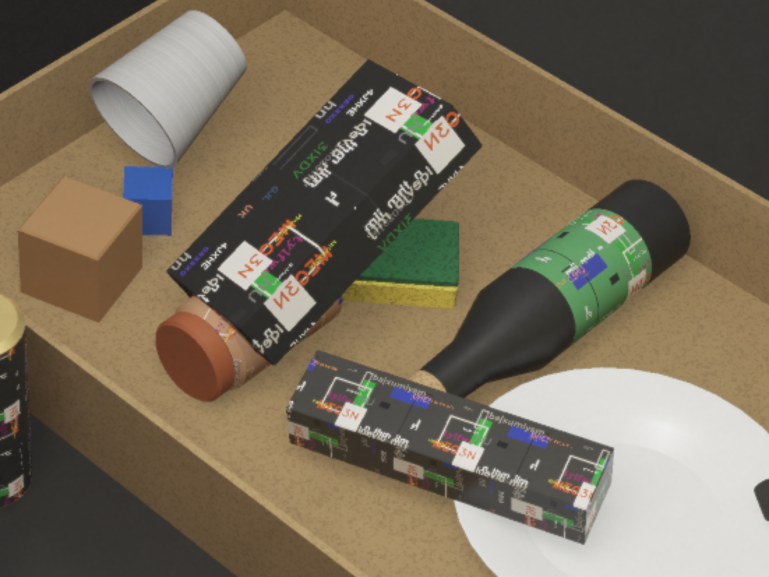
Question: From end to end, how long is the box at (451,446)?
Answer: 0.18 m

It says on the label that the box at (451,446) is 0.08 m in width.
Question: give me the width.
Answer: 0.08 m

